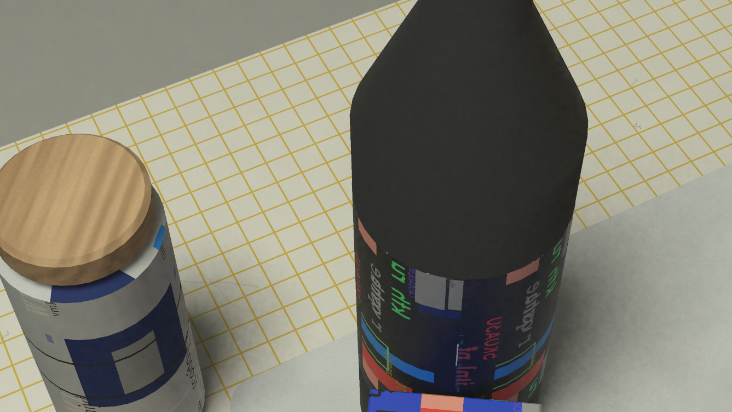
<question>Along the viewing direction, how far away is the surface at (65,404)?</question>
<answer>53.1cm.</answer>
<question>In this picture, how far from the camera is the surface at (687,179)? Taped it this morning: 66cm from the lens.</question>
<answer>66cm.</answer>
